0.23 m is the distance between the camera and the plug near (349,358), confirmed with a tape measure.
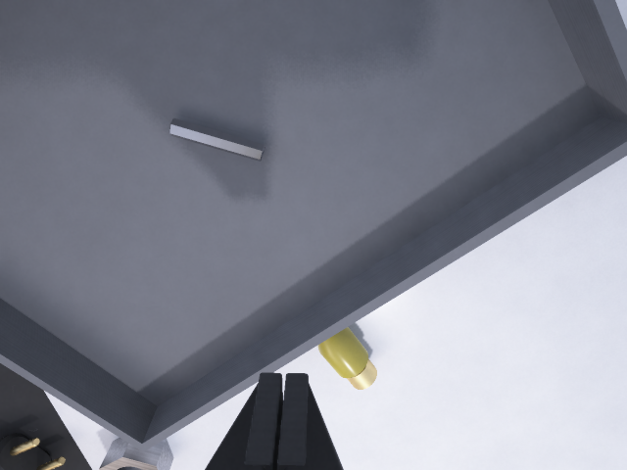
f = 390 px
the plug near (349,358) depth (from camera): 0.23 m
